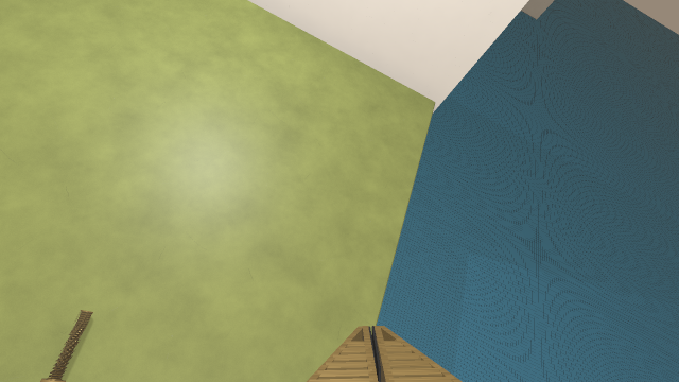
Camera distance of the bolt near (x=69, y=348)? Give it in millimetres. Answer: ~310 mm
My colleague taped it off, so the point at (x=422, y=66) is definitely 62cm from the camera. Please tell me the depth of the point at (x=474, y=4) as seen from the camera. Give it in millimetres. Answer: ~510 mm
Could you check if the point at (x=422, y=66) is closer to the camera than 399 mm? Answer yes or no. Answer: no
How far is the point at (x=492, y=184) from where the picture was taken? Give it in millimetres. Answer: ~1579 mm
